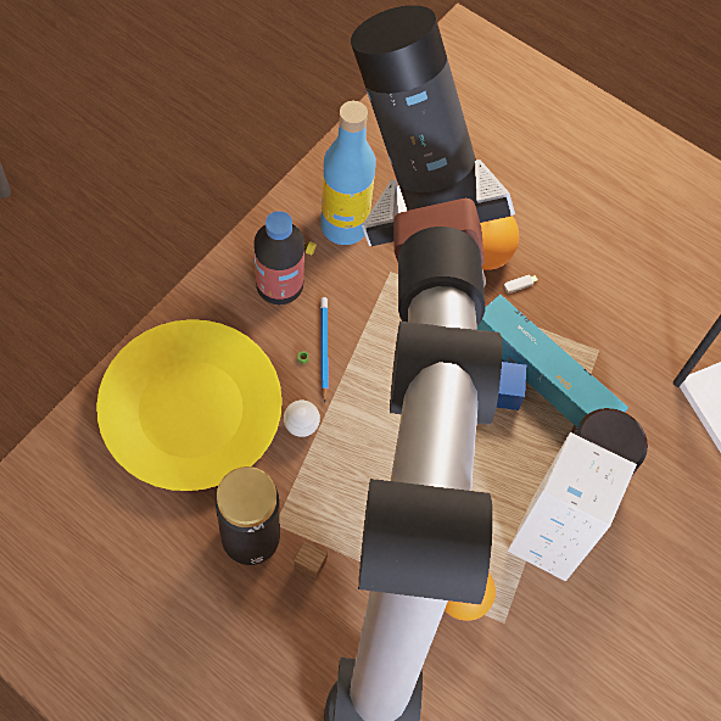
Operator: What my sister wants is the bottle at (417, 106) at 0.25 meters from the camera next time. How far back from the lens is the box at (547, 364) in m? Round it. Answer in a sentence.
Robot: I'd estimate 1.35 meters.
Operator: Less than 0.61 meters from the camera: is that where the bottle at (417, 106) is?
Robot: no
